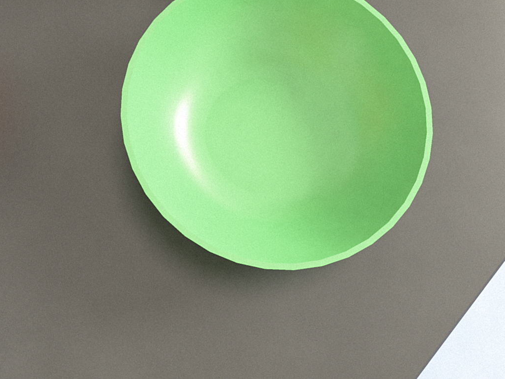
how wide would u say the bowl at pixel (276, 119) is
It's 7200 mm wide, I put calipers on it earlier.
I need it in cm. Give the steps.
7200 mm can't be right, so I'll go by the picture.
Distance from the camera ≈ 38.9 cm
Endpoints: (165, 8), (387, 230)
Size in the image = √((387 - 165)² + (230 - 8)²) = 314 px
Focal length ≈ 770 px
True size = distance from the camera · size in the image / focal length = 38.9 · 314 / 770 = 15.9 cm
